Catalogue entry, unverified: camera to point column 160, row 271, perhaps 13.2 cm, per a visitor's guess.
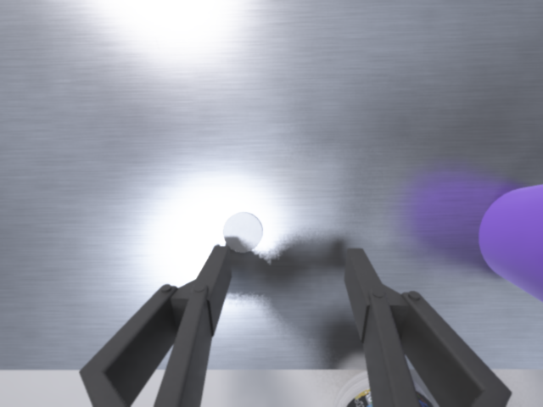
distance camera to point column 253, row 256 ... 18 cm
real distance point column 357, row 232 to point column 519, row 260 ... 7.9 cm
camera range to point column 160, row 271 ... 18.2 cm
